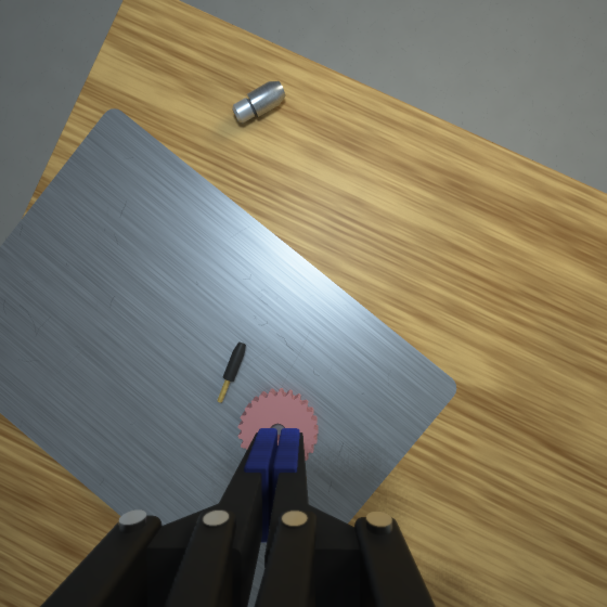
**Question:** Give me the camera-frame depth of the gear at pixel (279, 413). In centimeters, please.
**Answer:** 26.3 centimetres.

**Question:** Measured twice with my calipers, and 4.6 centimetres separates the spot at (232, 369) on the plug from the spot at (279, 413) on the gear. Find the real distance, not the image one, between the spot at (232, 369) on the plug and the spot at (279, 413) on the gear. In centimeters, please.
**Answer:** 4.6 centimetres.

